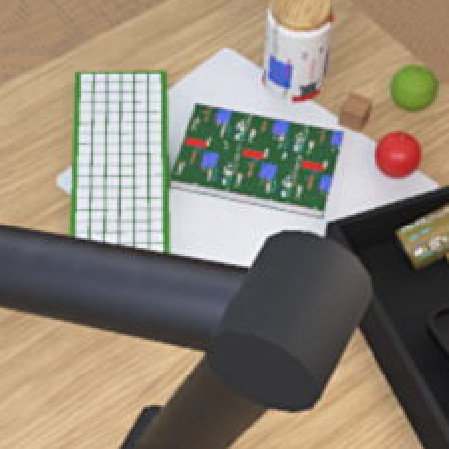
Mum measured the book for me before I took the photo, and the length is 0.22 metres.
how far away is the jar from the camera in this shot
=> roughly 1.64 metres
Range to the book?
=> roughly 1.67 metres
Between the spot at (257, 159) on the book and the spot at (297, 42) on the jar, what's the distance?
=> roughly 0.17 metres
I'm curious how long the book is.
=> 0.22 metres
